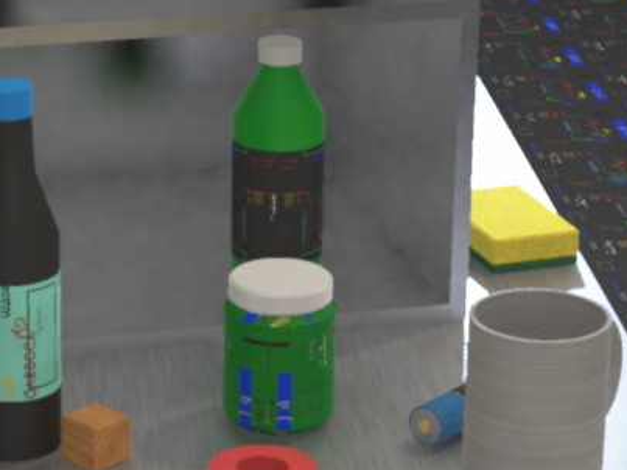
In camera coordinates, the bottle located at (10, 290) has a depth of 1.71 m.
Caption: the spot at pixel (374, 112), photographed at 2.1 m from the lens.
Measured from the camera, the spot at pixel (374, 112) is 2.1 m away.
